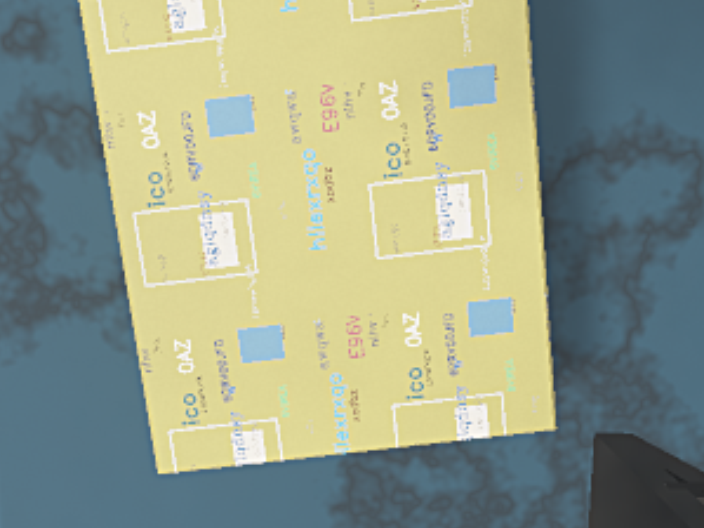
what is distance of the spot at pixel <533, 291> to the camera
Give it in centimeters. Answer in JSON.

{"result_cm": 24.7}

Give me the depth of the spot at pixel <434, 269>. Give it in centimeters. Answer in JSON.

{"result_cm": 24.4}

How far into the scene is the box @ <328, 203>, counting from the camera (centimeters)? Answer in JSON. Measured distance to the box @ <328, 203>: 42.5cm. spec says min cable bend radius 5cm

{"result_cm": 42.5}

